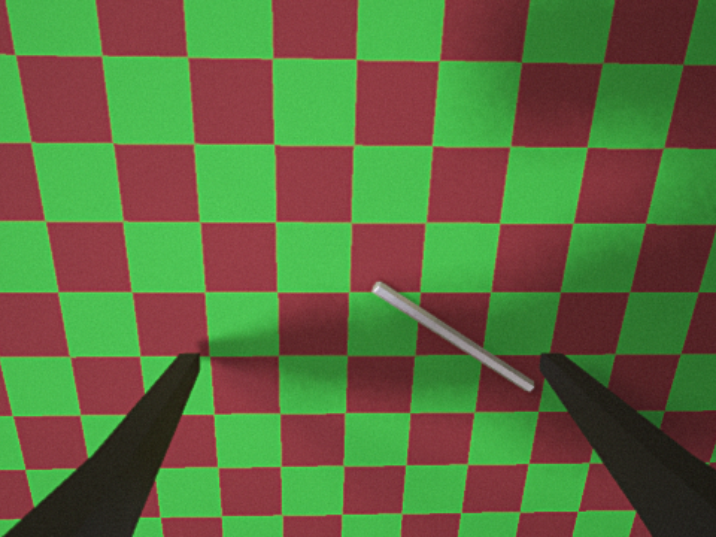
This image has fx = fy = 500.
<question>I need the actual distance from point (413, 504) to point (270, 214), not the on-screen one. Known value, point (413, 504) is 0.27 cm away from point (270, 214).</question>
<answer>About 9.7 cm, going by the photo. Is 0.27 cm a typo?</answer>
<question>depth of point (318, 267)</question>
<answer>12.1 cm</answer>
